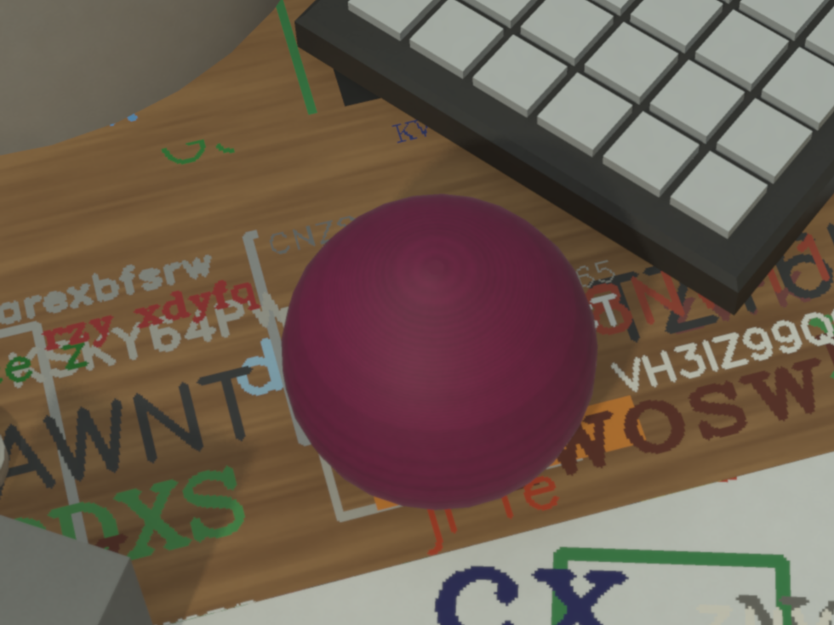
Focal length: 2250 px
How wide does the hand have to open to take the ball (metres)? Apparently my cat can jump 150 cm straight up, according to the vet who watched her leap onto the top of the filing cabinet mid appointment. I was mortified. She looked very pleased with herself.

approx. 0.065 m

